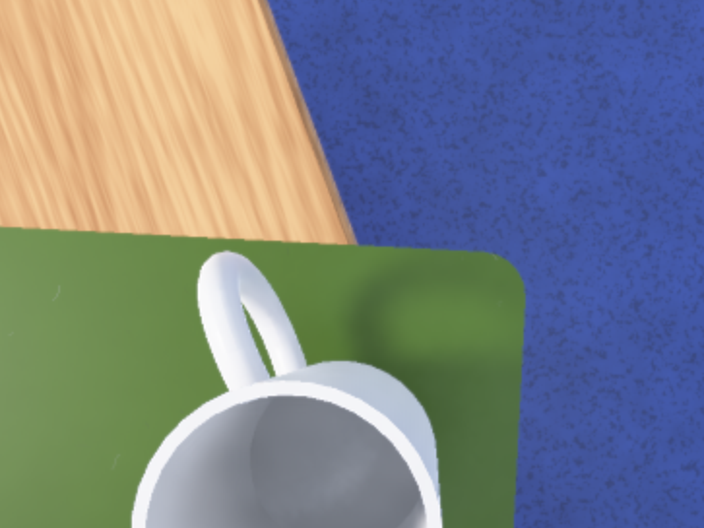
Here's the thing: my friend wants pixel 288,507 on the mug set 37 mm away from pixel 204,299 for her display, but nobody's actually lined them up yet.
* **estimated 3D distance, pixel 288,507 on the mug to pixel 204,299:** 107 mm.
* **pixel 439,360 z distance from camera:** 269 mm.
